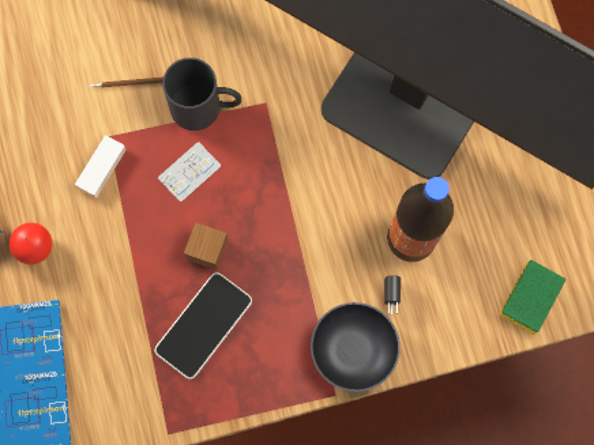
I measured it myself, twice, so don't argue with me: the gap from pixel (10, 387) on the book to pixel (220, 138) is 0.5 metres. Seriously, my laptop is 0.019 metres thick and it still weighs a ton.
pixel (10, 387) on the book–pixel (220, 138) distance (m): 0.5
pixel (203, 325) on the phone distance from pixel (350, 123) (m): 0.4
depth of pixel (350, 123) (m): 1.9
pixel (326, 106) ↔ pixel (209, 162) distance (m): 0.2
